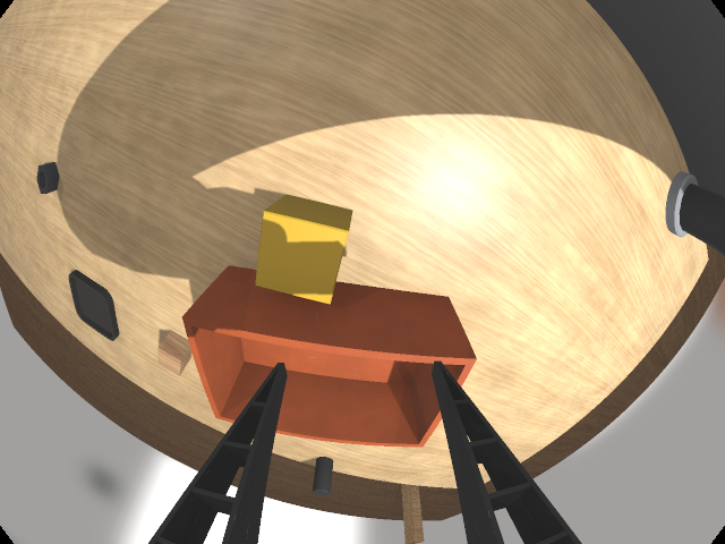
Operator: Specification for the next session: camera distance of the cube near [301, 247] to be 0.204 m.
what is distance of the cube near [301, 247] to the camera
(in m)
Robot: 0.171
